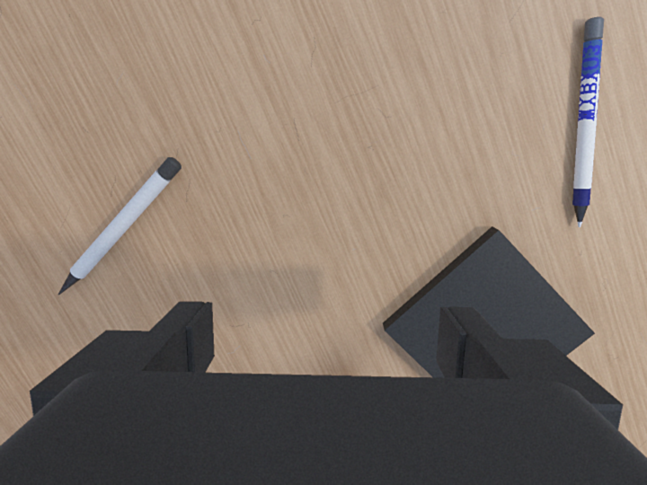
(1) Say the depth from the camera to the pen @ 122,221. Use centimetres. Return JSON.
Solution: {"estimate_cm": 20.4}
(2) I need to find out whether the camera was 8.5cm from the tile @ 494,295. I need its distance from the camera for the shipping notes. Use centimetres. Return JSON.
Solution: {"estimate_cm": 20.5}
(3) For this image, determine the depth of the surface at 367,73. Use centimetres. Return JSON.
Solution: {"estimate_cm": 19.2}
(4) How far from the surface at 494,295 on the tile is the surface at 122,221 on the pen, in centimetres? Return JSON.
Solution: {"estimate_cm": 18.8}
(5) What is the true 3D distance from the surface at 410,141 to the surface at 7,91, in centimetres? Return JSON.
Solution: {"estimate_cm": 19.5}
